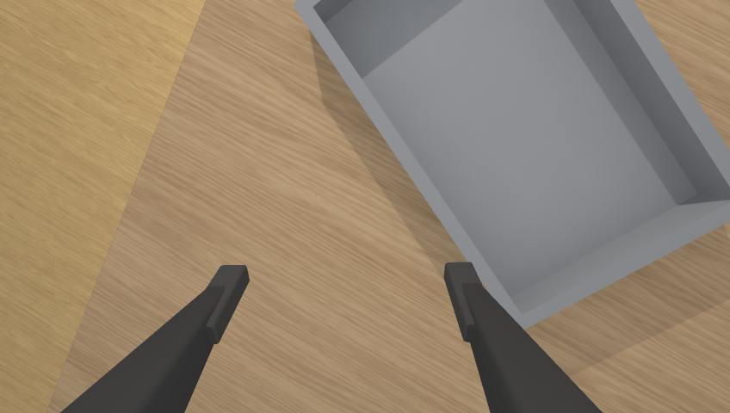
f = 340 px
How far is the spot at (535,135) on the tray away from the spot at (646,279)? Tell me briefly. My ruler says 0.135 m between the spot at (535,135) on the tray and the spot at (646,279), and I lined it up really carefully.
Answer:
I get 0.135 m.
